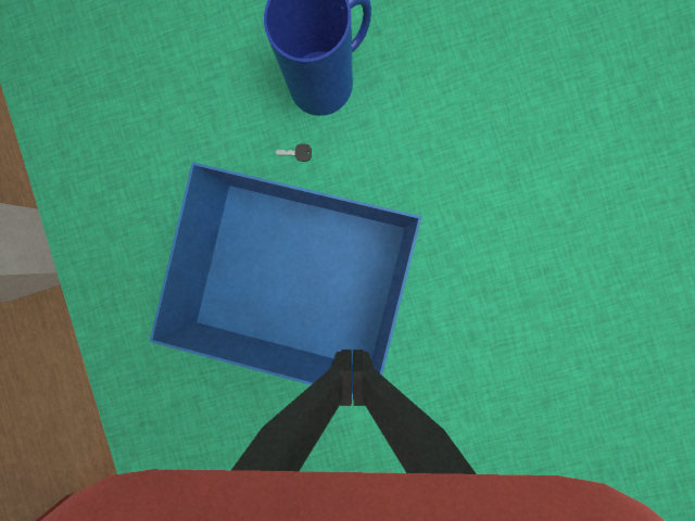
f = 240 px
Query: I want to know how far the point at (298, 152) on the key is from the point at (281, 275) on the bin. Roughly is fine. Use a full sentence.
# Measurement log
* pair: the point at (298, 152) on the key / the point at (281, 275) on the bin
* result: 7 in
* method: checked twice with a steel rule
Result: In the real scene, the point at (298, 152) on the key and the point at (281, 275) on the bin are separated by 7 in, point to point.
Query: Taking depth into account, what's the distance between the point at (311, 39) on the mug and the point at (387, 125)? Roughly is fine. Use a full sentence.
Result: The point at (311, 39) on the mug and the point at (387, 125) are 6 in apart.
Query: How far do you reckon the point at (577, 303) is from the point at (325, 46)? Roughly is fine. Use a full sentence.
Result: The segment joining the point at (577, 303) and the point at (325, 46) has a length of 20 in.
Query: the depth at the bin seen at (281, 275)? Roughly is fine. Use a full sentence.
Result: The bin seen at (281, 275) has a depth from the camera of 14 in.
